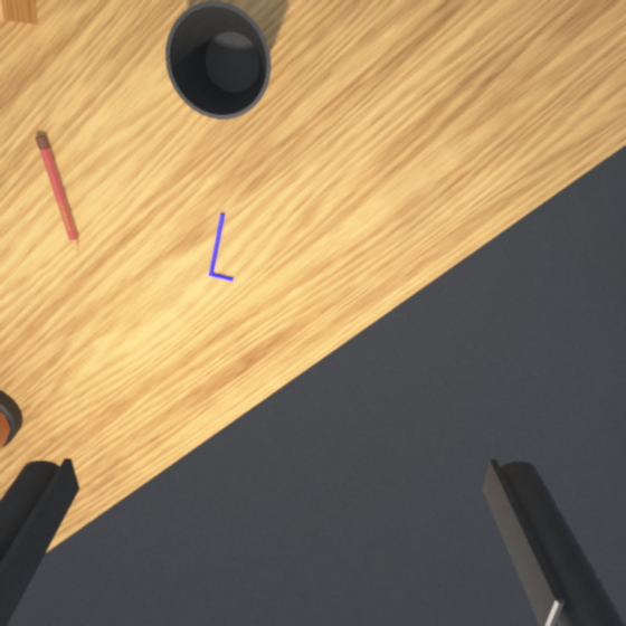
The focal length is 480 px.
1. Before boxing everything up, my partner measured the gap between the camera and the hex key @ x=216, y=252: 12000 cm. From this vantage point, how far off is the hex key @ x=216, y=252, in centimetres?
About 49 cm, going by the photo. Is 12000 cm a typo?
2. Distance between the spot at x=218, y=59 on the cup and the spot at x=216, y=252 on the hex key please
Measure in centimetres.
About 17.5 cm.
